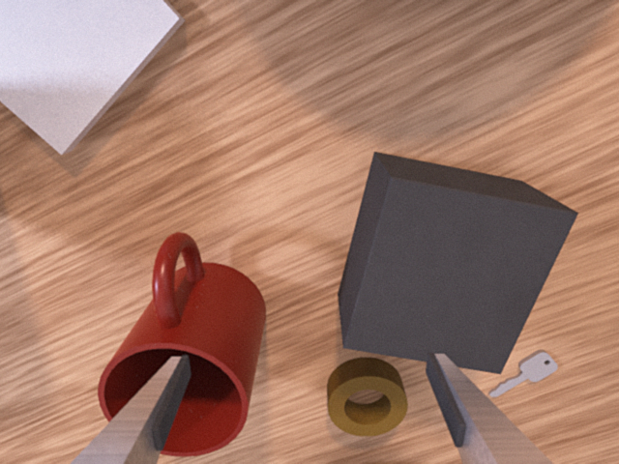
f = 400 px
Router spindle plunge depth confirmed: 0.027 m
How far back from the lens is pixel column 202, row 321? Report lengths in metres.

0.202 m

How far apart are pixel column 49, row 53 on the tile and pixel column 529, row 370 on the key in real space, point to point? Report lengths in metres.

0.349 m

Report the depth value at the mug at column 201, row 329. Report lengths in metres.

0.197 m

